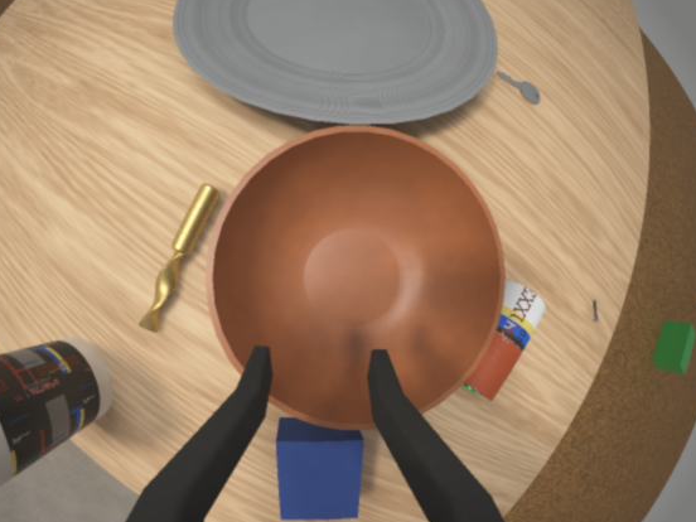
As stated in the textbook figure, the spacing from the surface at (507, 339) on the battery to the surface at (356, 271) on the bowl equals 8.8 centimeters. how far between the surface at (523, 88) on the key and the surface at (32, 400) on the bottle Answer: Approx. 35.7 centimeters
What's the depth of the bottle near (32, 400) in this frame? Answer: Approx. 7.3 centimeters
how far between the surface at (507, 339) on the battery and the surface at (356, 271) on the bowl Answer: 8.8 centimeters
